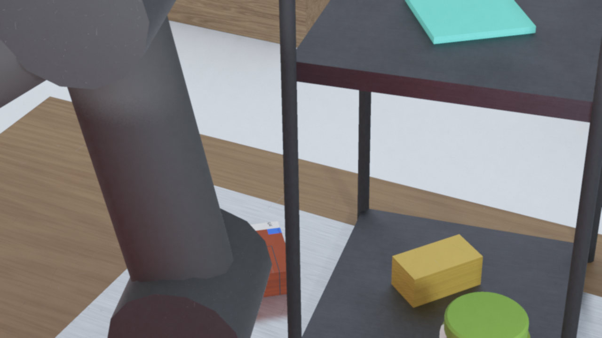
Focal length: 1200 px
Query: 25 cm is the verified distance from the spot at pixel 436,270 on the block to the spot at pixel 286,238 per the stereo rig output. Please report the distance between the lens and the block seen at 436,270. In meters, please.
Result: 1.531 meters
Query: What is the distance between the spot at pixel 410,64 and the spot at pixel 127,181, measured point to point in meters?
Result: 0.329 meters
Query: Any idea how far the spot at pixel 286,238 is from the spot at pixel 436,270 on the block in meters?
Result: 0.25 meters
